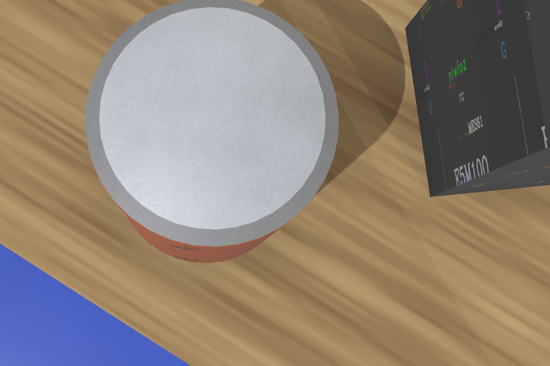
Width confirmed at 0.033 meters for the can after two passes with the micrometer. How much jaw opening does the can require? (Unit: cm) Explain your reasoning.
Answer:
Real span ≈ 3.3 cm (as stated)
No estimate is needed, so the answer is 3.3 cm.
